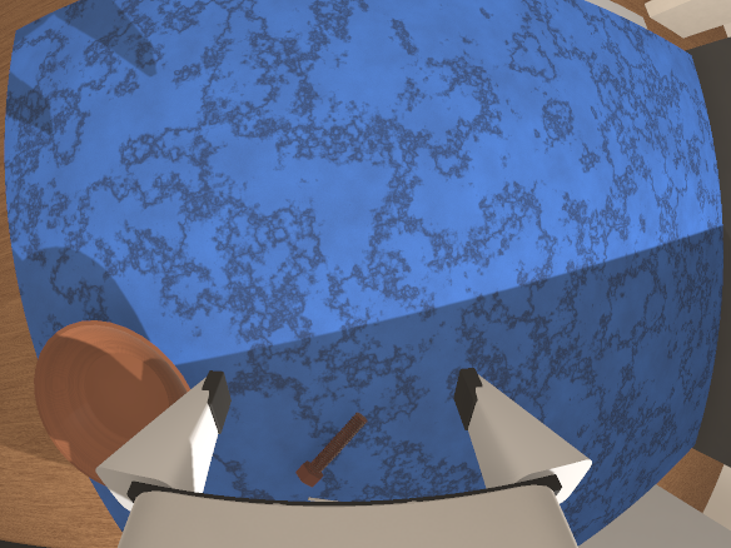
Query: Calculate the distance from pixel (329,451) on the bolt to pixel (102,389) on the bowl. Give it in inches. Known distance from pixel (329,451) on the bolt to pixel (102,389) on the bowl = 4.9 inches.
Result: 4.9 inches
